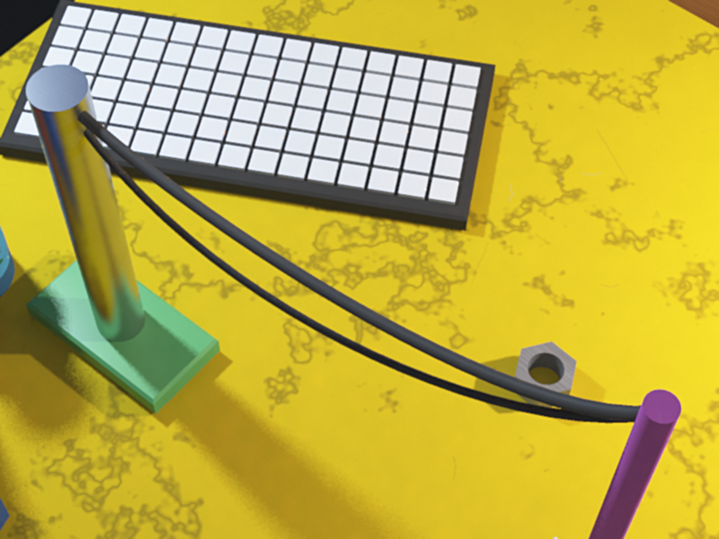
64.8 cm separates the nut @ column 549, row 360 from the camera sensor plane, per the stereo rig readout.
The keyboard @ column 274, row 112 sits 72.2 cm from the camera.
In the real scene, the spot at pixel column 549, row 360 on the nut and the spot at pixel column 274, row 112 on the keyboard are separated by 20.2 cm, point to point.
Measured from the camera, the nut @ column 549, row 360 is 64.8 cm away.
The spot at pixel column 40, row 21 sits 179.8 cm from the camera.
